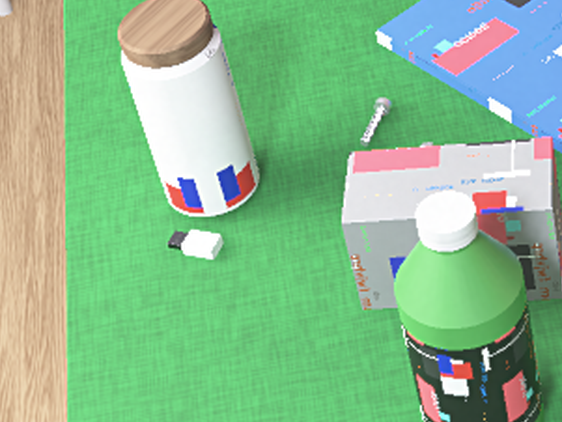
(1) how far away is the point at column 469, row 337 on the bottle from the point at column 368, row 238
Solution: 14.7cm.
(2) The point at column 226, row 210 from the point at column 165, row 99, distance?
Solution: 10.1cm.
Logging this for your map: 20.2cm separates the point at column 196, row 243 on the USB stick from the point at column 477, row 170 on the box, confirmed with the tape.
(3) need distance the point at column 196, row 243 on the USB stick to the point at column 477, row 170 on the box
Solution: 20.2cm.
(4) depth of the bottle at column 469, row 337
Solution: 90.4cm.
